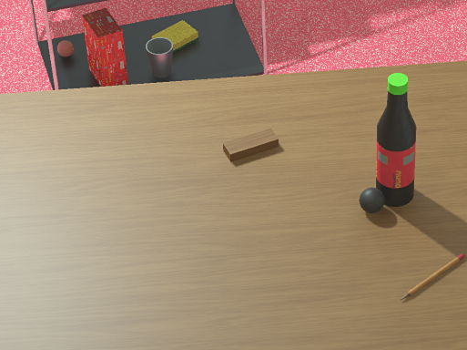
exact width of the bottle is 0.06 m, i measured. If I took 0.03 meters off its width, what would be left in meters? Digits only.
0.03

